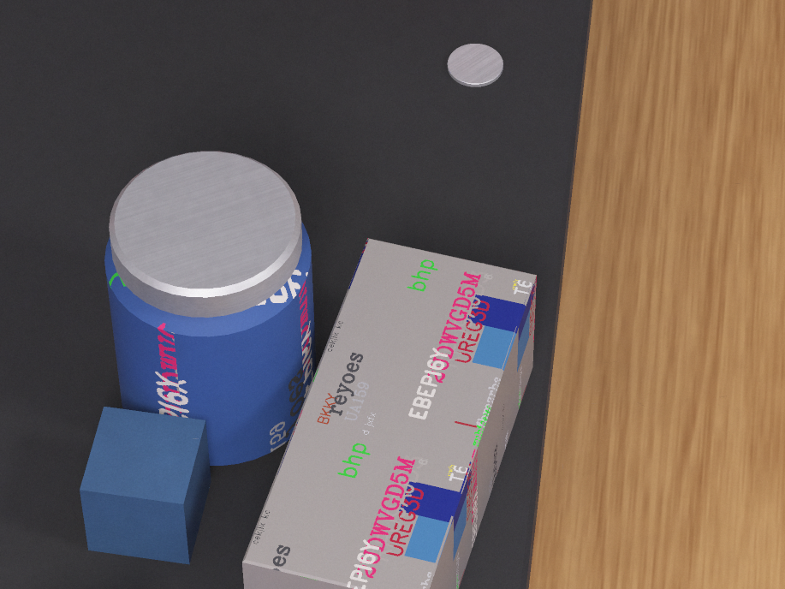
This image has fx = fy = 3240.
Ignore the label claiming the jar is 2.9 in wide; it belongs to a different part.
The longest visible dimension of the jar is 4.6 in.
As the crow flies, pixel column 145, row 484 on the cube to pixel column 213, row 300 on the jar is 2.9 in.
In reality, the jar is 2.8 in wide.
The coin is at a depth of 51.5 in.
